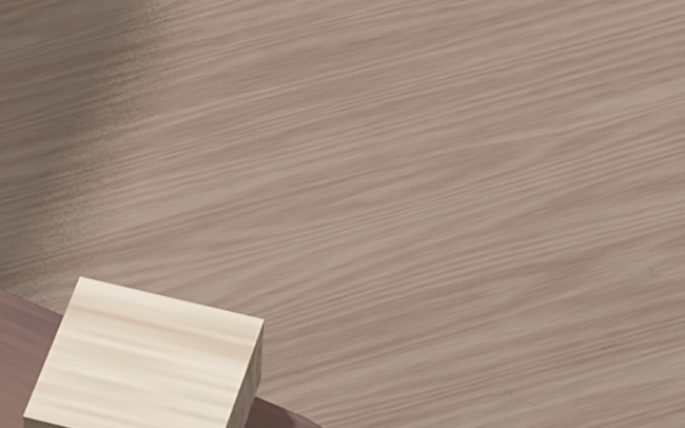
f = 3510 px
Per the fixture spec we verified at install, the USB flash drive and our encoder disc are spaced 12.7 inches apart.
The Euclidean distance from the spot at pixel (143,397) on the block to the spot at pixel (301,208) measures 10.1 inches.
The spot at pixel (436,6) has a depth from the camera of 39.9 inches.
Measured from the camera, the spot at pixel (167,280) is 37.1 inches away.
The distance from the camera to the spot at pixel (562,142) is 38.7 inches.
